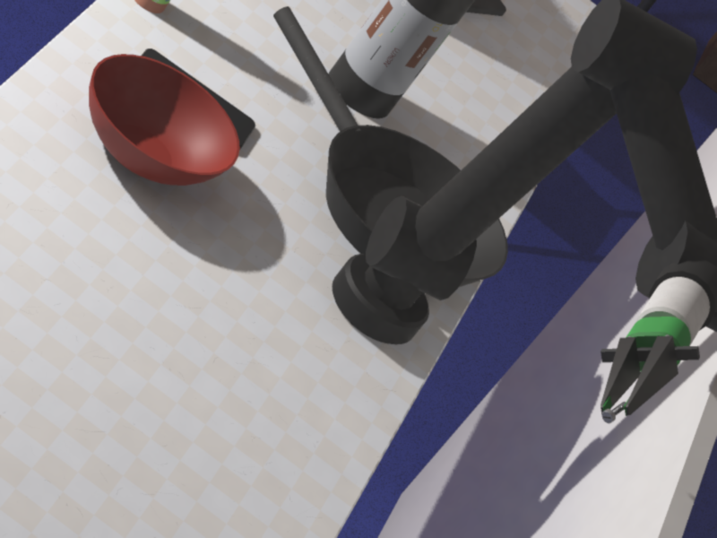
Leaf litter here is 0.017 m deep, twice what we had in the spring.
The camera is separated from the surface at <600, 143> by 5.25 m.
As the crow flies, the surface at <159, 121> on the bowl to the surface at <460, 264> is 0.37 m.
